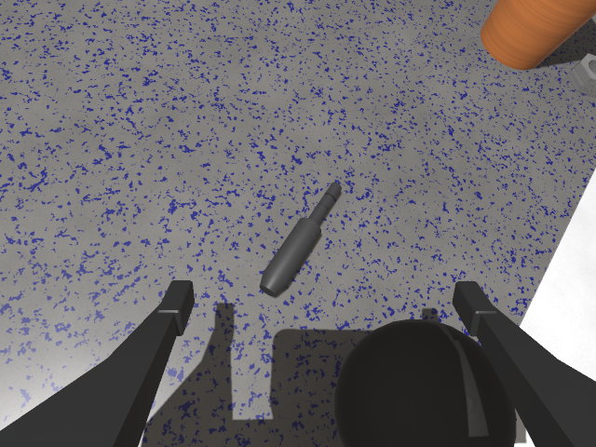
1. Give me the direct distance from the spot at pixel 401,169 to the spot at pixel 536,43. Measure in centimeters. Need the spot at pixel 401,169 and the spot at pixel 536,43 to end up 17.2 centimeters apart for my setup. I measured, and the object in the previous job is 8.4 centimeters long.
13.8 centimeters.
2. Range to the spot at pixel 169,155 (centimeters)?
23 centimeters.
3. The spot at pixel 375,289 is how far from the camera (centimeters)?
22.2 centimeters.
